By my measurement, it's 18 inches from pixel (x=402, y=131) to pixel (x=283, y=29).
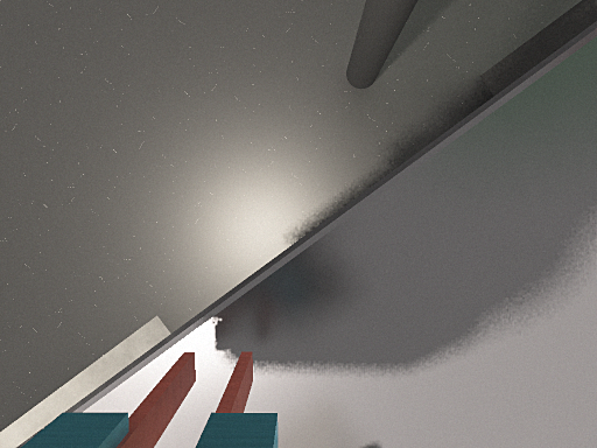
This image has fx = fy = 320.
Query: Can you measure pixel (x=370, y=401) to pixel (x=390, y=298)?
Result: about 1.5 inches
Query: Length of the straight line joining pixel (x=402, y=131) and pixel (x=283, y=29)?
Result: 18 inches
